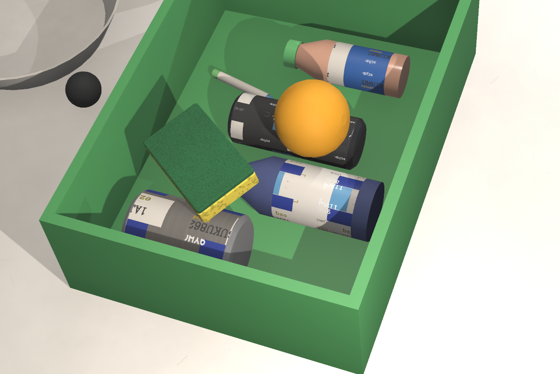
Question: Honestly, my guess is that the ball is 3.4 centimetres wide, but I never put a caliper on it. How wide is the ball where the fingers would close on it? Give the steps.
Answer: Depth ≈ 123.1 cm
Edge pixels: (65, 89), (101, 89)
Size in pixels = 101 - 65 = 36 px
Focal length ≈ 1130 px
Physical size = depth × size in pixels / focal length = 123.1 × 36 / 1130 = 3.9 cm
